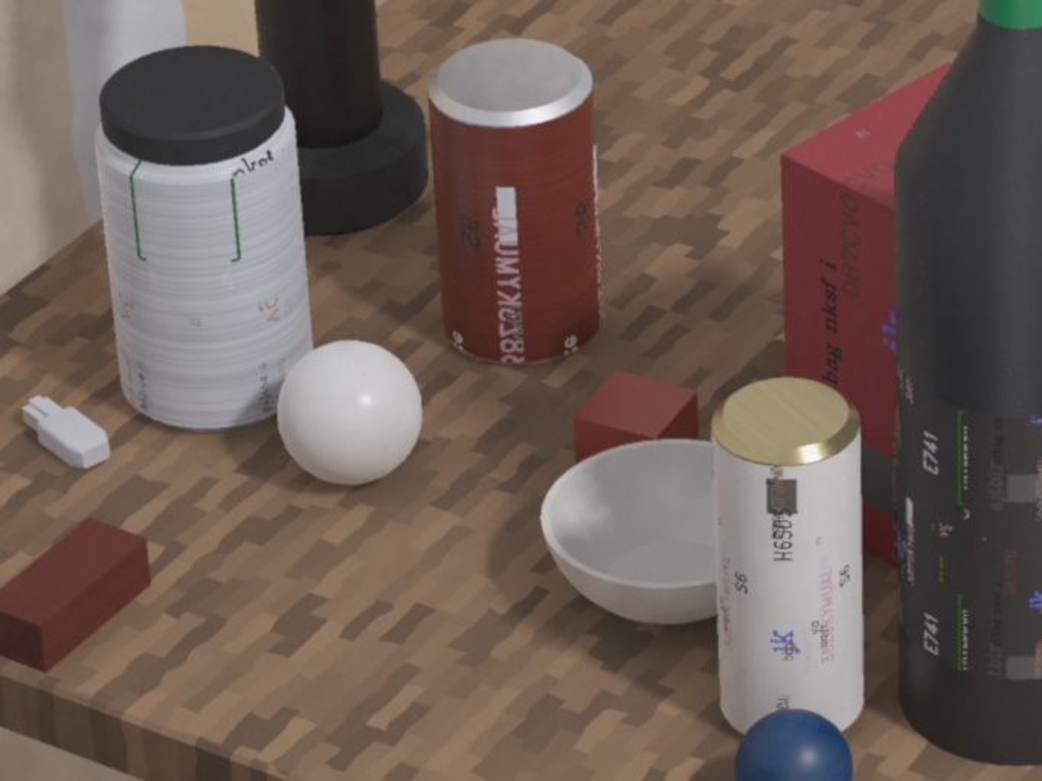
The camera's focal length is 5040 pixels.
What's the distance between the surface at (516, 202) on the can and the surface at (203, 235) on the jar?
0.13 m
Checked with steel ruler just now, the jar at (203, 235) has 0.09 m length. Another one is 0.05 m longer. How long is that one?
0.14 m
